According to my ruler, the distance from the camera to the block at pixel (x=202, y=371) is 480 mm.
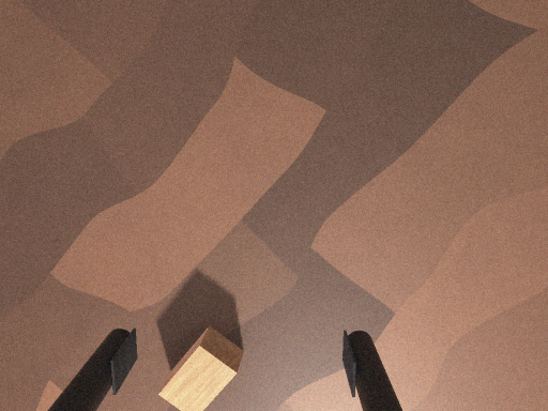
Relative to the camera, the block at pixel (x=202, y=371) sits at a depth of 480 mm.
